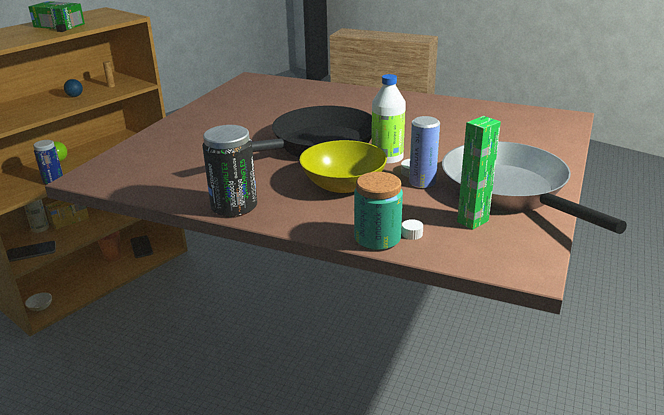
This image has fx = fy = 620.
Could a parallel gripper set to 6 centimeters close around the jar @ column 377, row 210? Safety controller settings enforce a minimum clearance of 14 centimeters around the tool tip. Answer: no
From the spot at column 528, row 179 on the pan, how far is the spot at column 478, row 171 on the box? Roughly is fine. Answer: approx. 26 centimeters
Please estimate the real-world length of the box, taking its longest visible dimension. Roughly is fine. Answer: approx. 20 centimeters
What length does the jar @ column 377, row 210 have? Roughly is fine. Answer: approx. 13 centimeters
